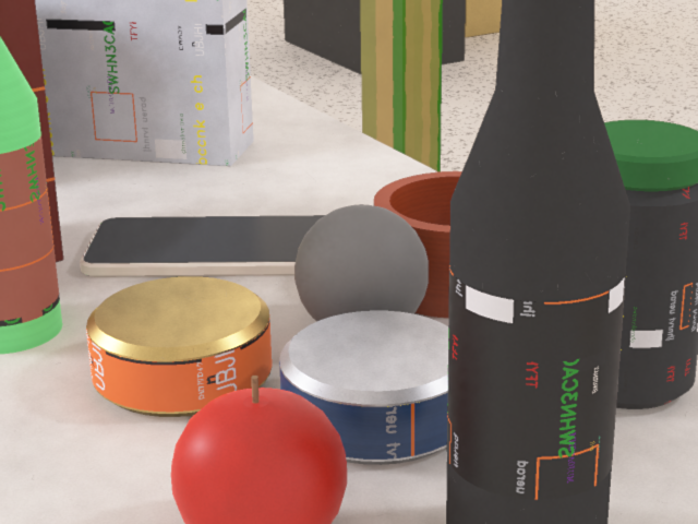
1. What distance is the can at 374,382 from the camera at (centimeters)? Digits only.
54.6
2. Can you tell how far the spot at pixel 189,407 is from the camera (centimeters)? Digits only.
58.7
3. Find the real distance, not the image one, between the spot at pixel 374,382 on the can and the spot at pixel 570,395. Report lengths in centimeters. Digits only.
12.2
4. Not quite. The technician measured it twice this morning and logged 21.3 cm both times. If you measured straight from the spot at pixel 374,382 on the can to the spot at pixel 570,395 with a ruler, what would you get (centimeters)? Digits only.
21.3
